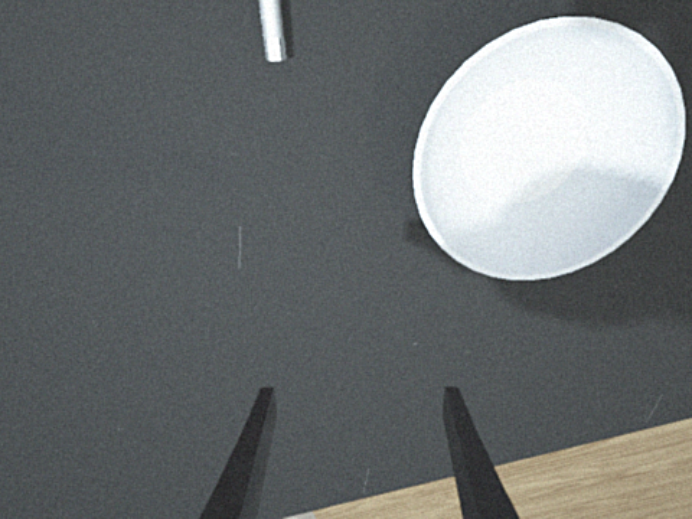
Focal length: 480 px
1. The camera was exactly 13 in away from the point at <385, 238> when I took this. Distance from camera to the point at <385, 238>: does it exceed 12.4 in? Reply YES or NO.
YES
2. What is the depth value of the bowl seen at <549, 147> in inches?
It's 11.6 in away.
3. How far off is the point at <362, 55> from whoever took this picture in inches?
Depth: 10.8 in.
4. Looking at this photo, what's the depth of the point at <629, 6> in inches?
10.2 in.
